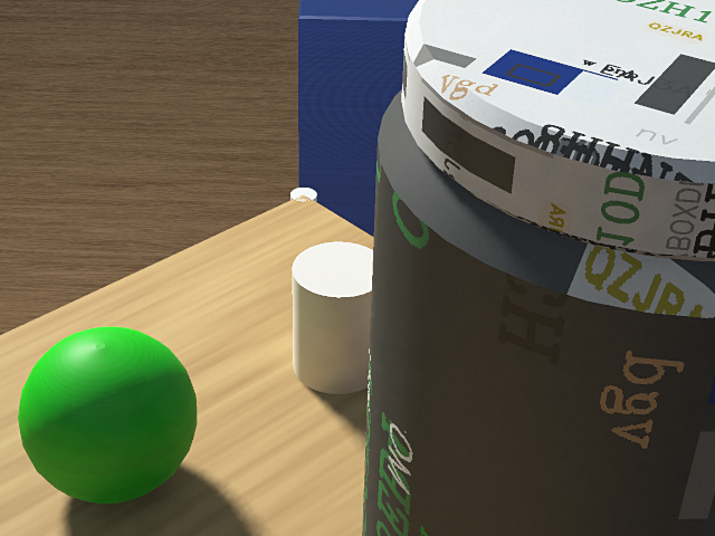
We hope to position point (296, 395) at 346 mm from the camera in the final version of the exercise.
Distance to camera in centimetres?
approx. 31.4 centimetres
